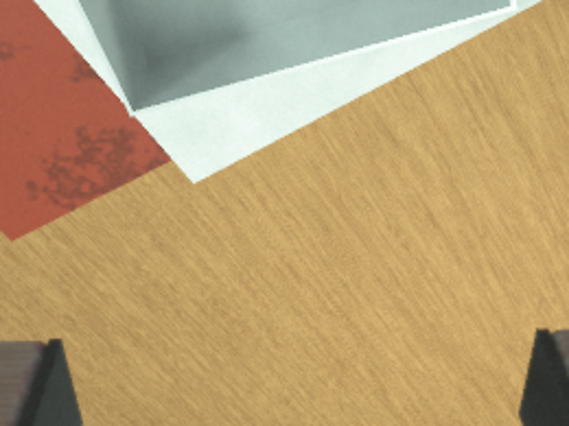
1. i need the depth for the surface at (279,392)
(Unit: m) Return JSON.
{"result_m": 2.24}
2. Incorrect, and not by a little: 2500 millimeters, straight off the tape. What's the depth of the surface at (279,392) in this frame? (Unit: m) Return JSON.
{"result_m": 2.5}
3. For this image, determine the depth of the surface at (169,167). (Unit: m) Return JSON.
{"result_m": 1.9}
